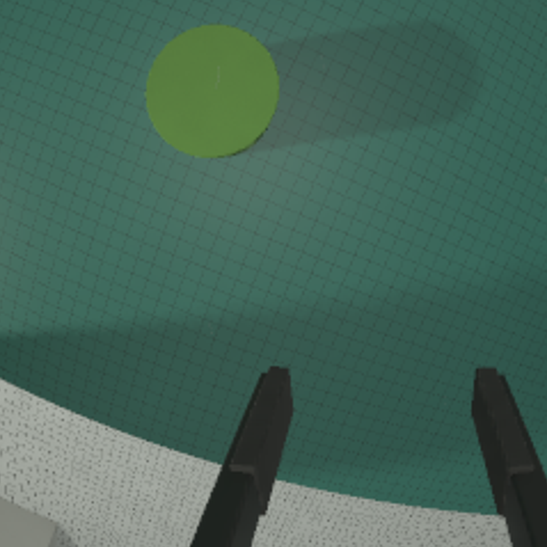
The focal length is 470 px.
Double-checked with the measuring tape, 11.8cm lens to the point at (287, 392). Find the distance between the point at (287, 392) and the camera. It's 11.8cm away.
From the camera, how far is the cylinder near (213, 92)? 16.2cm from the camera.
